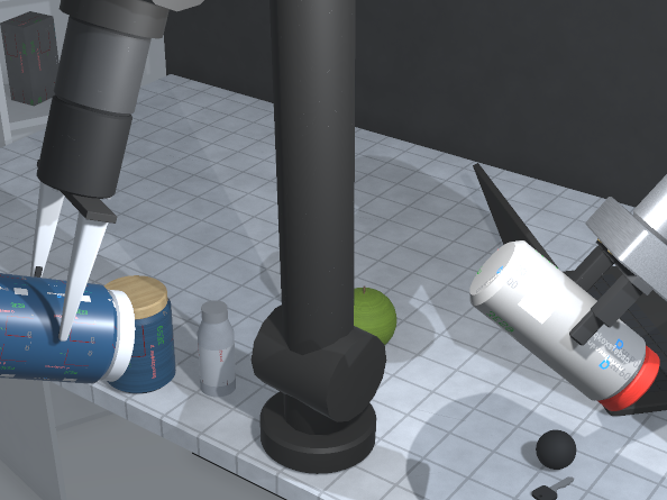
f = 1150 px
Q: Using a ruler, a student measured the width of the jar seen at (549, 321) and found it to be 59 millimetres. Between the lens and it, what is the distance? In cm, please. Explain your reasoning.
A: Physical span ≈ 5.9 cm (from the question)
Edge pixels: (539, 359), (590, 296)
Span in pixels = √((590 - 539)² + (359 - 296)²) = 81 px
Depth = focal length × physical span / span in pixels = 1150 × 5.9 / 81 = 83.8 cm
